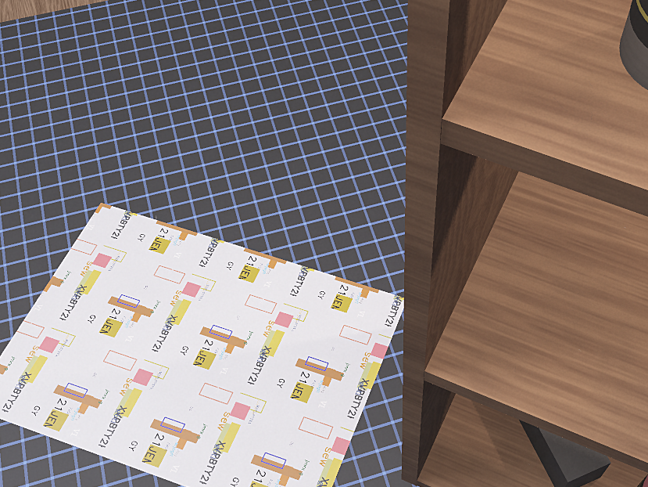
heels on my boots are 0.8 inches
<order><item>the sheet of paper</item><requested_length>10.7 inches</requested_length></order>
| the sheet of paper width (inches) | 8.2 |
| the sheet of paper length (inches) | 11.6 |
